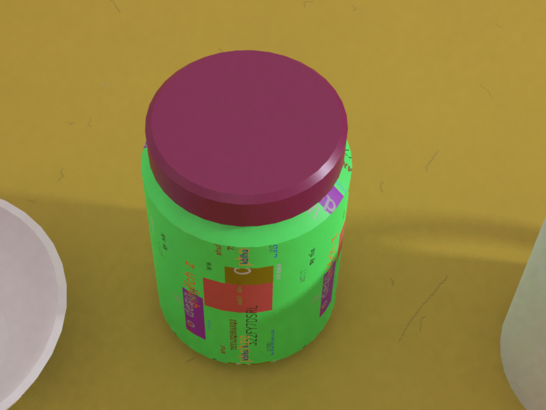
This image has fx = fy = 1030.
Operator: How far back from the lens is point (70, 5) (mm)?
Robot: 489
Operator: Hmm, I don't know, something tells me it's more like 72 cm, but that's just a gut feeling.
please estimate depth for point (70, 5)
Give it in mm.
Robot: 489
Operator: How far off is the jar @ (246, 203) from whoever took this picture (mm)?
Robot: 297
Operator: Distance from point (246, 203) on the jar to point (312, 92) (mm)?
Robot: 46
